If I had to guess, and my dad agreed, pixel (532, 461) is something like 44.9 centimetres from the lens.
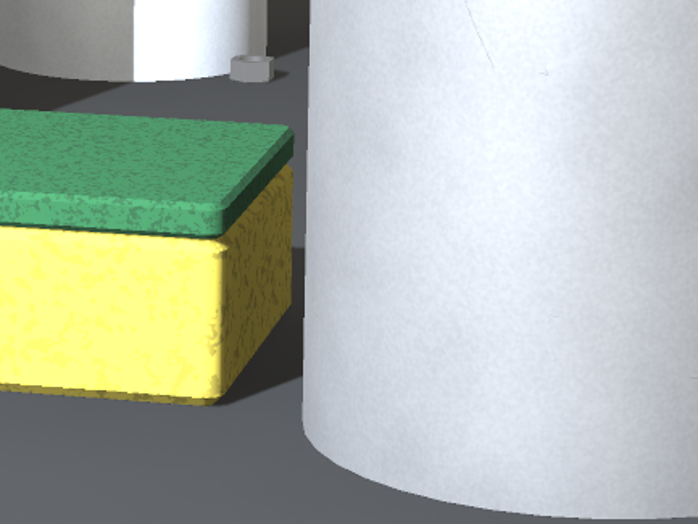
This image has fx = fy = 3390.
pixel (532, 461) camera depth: 50.8 centimetres
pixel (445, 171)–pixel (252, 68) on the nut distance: 31.6 centimetres
